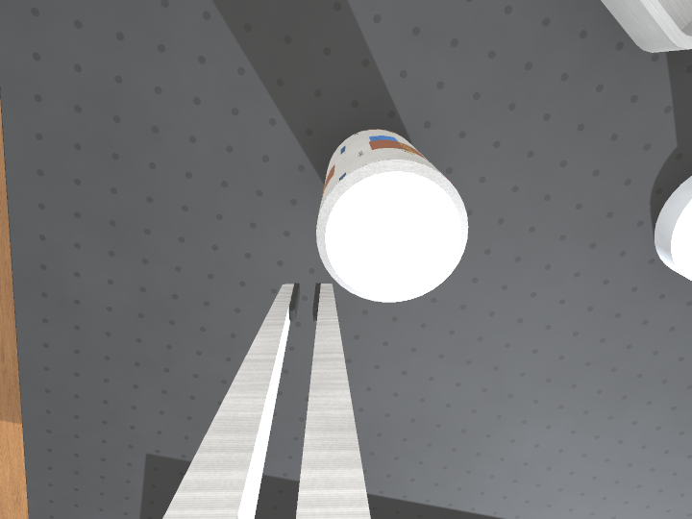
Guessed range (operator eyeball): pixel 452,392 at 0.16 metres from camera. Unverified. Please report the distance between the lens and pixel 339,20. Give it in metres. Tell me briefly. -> The camera sees pixel 339,20 at a depth of 0.247 metres.
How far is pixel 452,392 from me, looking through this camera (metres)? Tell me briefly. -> The range from the camera to pixel 452,392 is 0.363 metres.
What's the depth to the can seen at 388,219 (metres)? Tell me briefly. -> The depth of the can seen at 388,219 is 0.17 metres.
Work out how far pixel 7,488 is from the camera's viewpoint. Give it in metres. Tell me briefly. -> The camera depth at pixel 7,488 is 1.739 metres.
